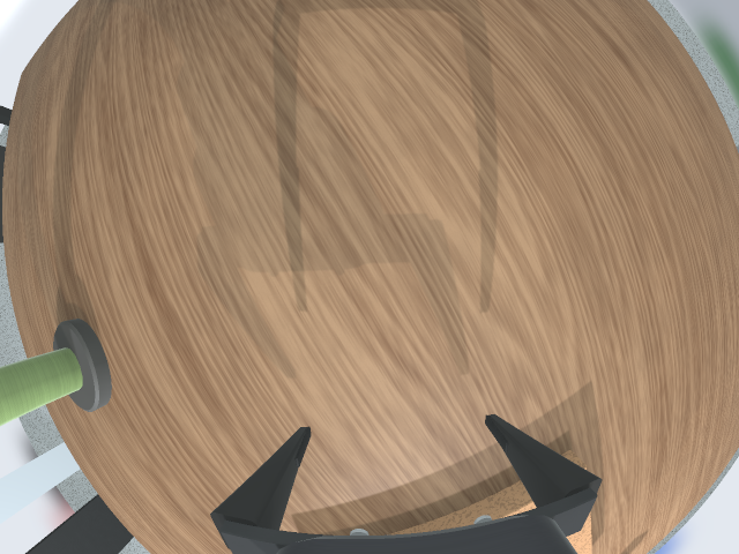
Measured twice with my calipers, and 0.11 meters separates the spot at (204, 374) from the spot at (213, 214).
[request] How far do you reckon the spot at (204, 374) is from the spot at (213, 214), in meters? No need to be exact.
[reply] I get 0.11 meters.
